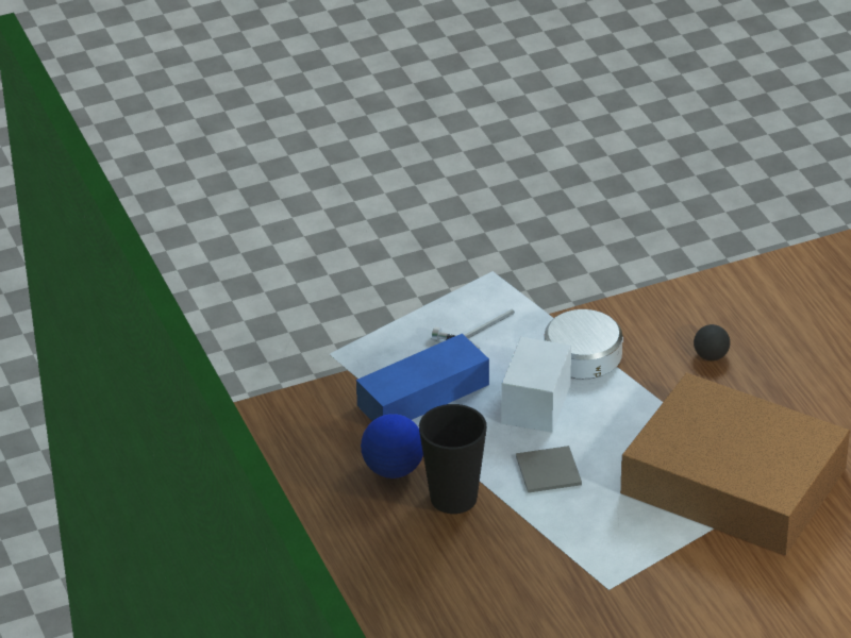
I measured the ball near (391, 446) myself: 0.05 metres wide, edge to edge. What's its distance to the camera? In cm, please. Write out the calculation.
Physical size ≈ 5.0 cm (given)
Edge pixels: (361, 451), (420, 441)
Size in pixels = √((420 − 361)² + (451 − 441)²) = 60 px
Focal length ≈ 2980 px
Depth = focal length × physical size ÷ size in pixels = 2980 × 5.0 ÷ 60 = 248.3 cm
